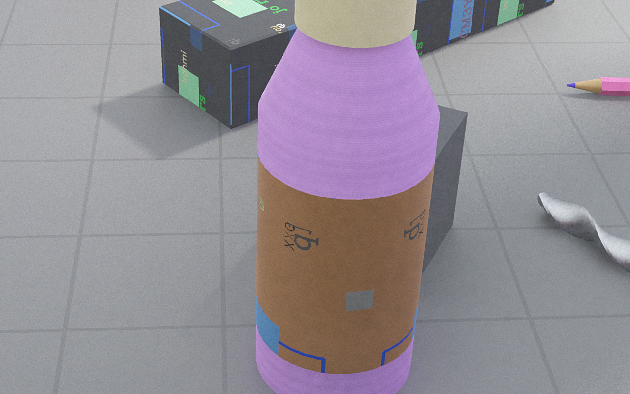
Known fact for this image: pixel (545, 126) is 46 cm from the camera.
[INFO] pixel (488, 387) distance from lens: 33 cm
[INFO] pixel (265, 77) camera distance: 45 cm
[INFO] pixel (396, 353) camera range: 32 cm
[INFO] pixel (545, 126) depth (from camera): 46 cm
